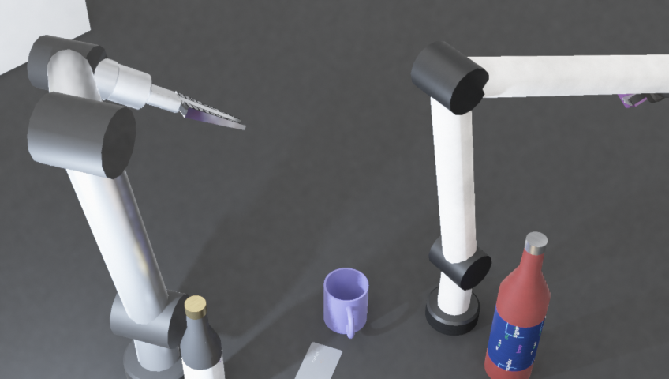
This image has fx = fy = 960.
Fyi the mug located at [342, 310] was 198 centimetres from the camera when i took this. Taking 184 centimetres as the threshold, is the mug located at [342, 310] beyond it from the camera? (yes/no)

yes

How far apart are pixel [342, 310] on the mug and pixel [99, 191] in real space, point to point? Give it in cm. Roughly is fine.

Straight line: 68 centimetres.

